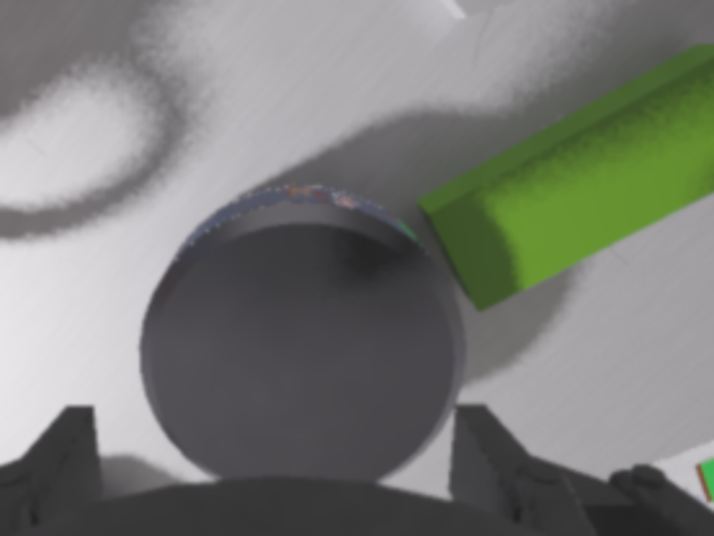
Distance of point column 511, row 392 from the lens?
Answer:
About 21.4 cm.
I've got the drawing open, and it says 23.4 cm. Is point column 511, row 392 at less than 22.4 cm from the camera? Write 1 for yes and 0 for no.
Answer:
0
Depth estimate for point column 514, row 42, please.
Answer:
About 20.2 cm.
